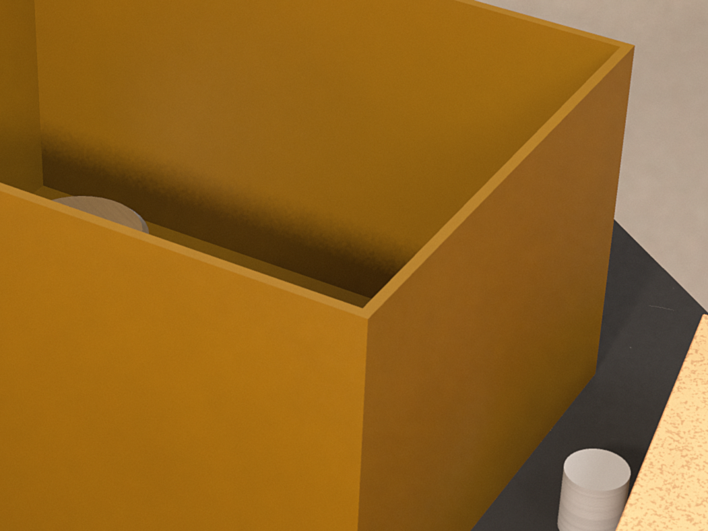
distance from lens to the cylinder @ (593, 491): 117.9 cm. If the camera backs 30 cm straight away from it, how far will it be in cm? 147.9 cm.
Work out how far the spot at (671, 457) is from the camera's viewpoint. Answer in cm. About 111.3 cm.
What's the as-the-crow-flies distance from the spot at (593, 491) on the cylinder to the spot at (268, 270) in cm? About 30.8 cm.
